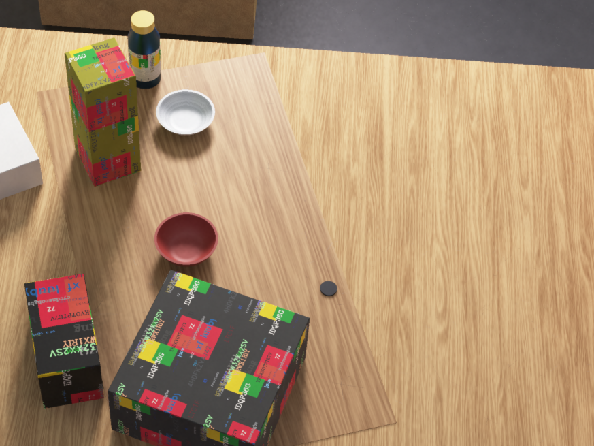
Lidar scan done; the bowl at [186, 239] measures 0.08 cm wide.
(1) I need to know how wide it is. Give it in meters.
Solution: About 0.08 m, going by the photo. Is 0.08 cm a typo?
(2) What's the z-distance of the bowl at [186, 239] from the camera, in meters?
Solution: about 1.77 m
